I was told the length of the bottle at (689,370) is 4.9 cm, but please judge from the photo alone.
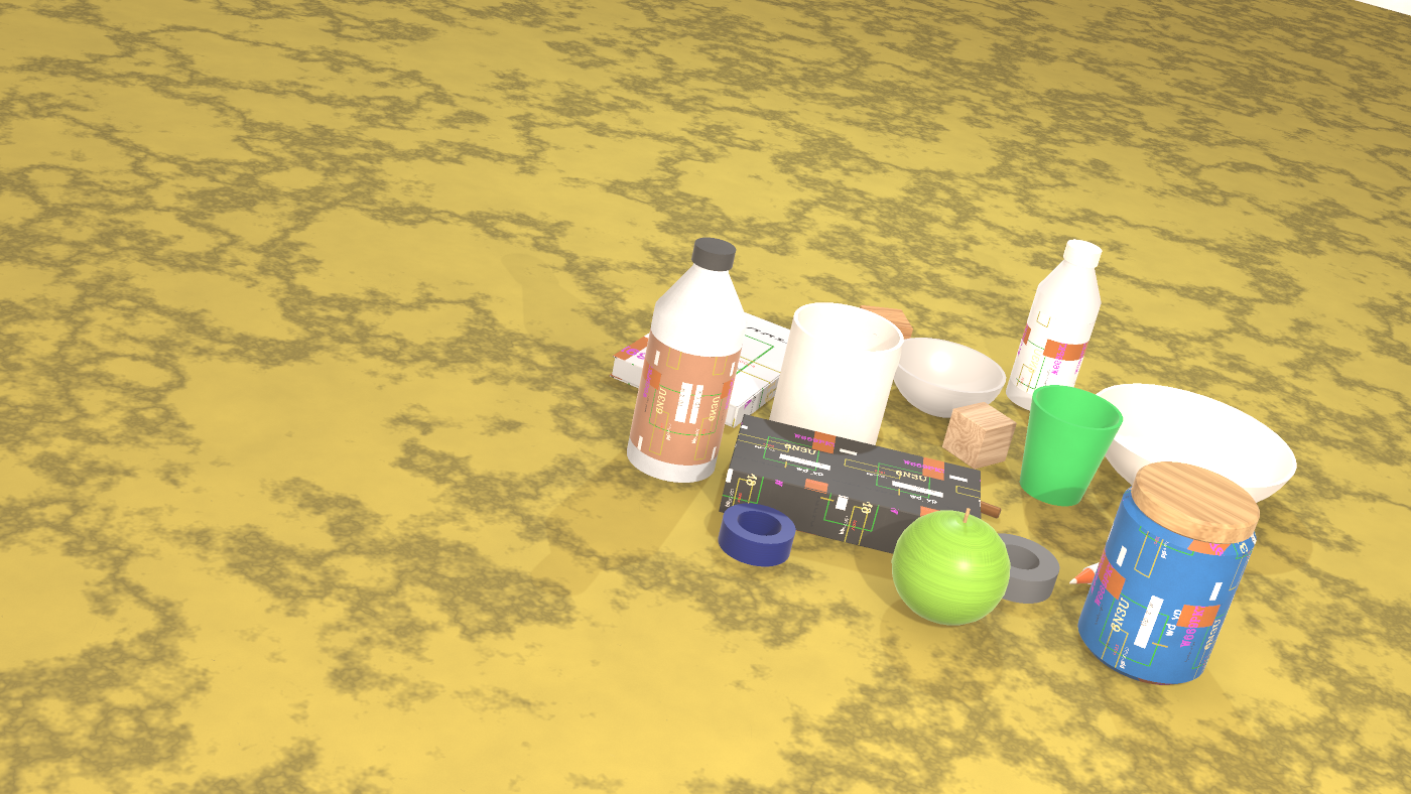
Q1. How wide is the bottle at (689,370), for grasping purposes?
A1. ~6.6 cm

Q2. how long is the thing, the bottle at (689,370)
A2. ~18.5 cm

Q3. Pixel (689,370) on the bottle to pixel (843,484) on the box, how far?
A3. ~13.9 cm

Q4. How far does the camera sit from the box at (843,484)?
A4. ~120.1 cm

